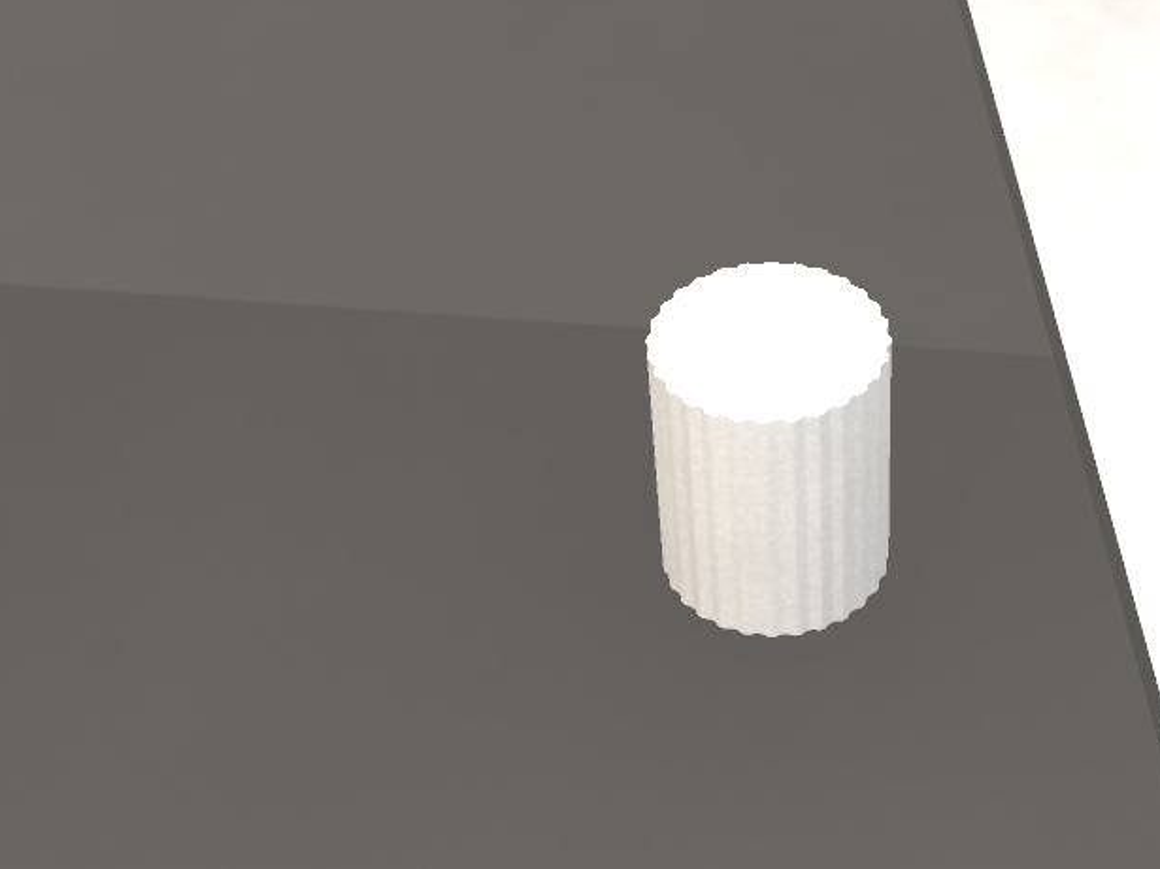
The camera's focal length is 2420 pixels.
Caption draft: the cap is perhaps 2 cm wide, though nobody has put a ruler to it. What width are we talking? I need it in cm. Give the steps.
Depth ≈ 24.1 cm
Opposite edges: (655, 449), (889, 449)
Size in the image = 889 - 655 = 234 px
Physical size = depth · size in the image / focal length = 24.1 · 234 / 2420 = 2.3 cm
